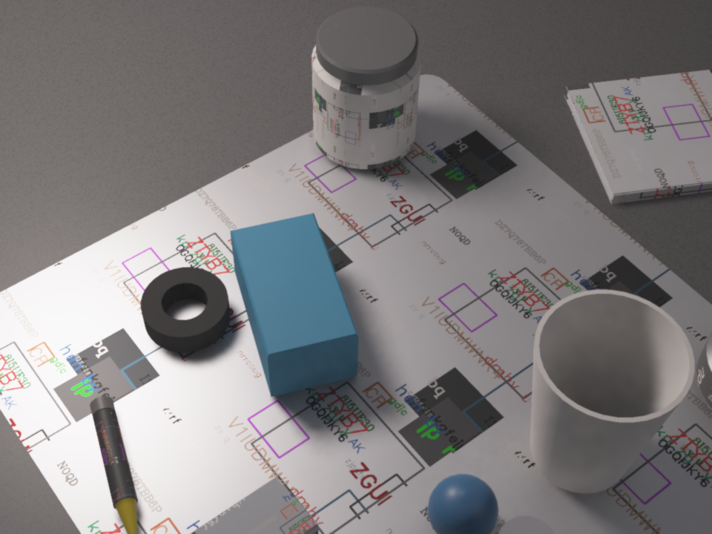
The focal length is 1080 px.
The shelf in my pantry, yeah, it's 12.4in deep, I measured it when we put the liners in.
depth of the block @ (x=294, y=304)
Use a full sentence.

The block @ (x=294, y=304) has a depth from the camera of 28.1in.

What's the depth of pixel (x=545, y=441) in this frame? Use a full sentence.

Pixel (x=545, y=441) has a depth from the camera of 25.9in.

